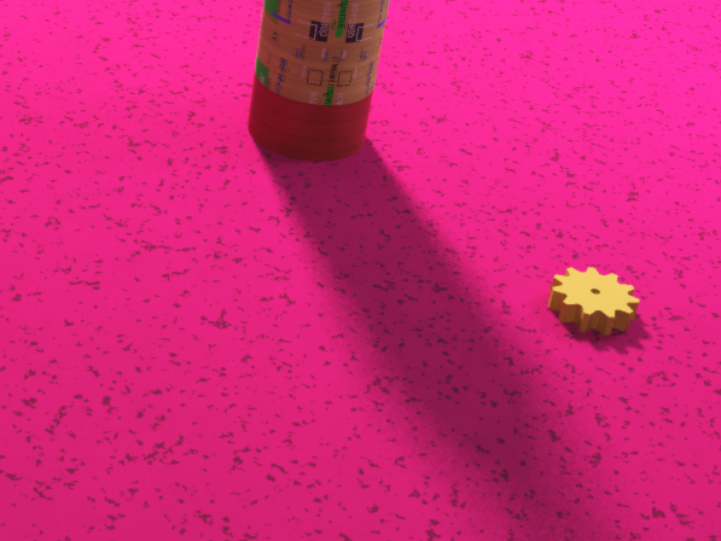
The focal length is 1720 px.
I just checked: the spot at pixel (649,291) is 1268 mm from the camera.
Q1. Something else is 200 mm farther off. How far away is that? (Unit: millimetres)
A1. 1468 mm

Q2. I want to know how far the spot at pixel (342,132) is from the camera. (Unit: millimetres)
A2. 1348 mm

